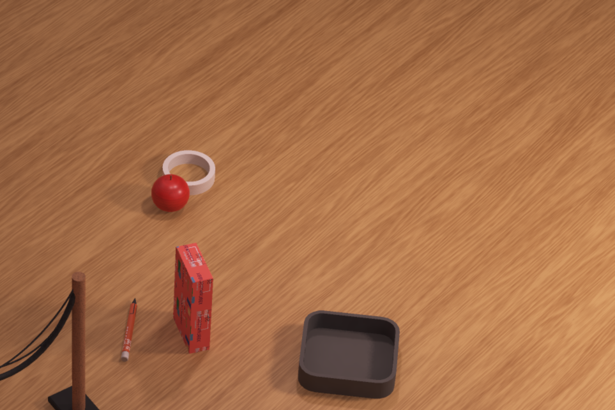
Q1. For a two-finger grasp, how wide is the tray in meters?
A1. roughly 0.16 m

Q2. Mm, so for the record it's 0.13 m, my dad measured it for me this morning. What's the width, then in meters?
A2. 0.13 m

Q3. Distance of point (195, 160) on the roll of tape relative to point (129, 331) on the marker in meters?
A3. Straight line: 0.36 m.

